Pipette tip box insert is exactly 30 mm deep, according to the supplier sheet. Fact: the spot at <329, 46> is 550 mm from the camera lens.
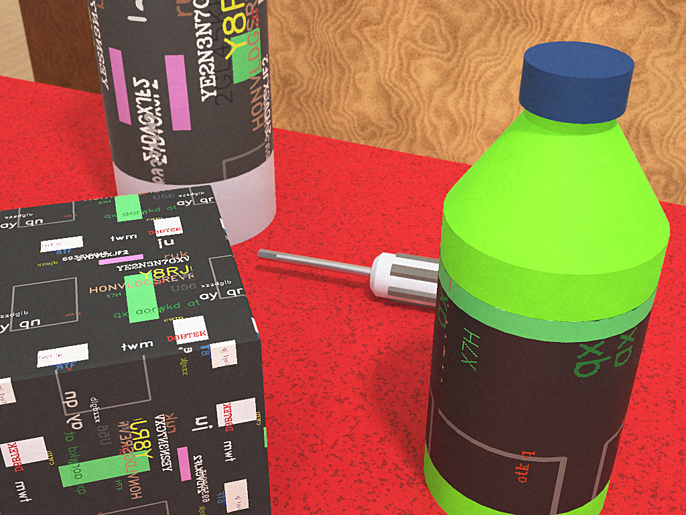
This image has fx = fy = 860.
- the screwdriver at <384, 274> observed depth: 295 mm
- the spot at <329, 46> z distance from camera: 550 mm
